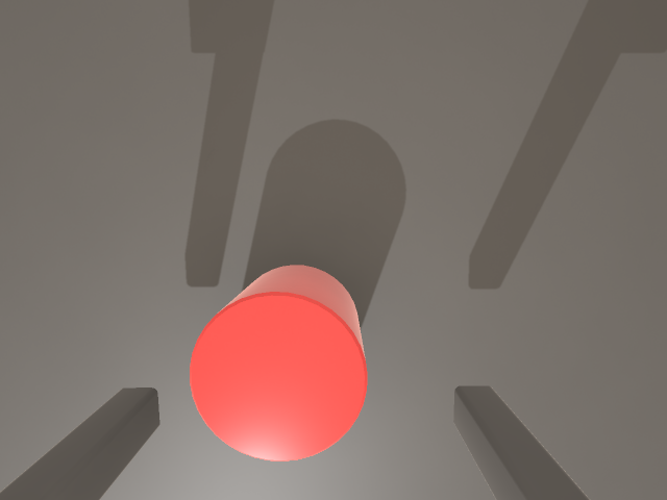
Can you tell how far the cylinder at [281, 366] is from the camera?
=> Roughly 10.5 centimetres from the viewpoint.
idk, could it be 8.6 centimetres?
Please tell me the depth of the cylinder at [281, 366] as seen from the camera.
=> Somewhere near 10.5 centimetres.
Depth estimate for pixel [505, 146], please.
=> Depth: 14.5 centimetres.
